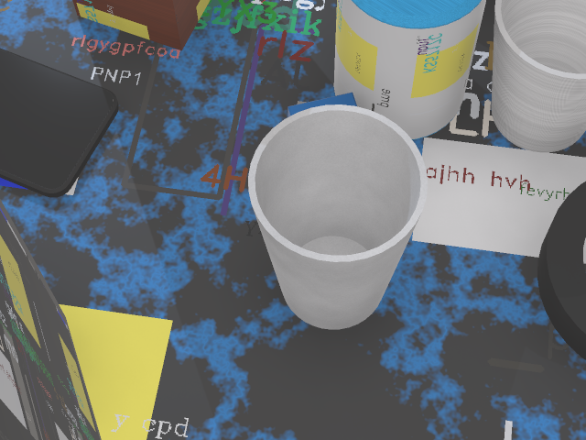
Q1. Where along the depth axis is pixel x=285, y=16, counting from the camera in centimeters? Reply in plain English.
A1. Seen from the camera, pixel x=285, y=16 lies at a depth of 63.1 cm.

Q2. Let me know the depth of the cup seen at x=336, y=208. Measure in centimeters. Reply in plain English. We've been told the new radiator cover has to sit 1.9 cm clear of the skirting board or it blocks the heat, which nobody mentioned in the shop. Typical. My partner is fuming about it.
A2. The camera sees the cup seen at x=336, y=208 at a depth of 53.8 cm.

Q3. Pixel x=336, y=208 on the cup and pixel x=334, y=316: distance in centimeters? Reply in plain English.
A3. The direct distance between pixel x=336, y=208 on the cup and pixel x=334, y=316 works out to 5.7 cm.

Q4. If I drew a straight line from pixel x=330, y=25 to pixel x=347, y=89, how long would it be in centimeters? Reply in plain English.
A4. A straight line from pixel x=330, y=25 to pixel x=347, y=89 would be 7.4 cm long.

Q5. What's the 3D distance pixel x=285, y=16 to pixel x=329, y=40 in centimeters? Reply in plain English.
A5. Straight-line distance, pixel x=285, y=16 to pixel x=329, y=40: 3.2 cm.

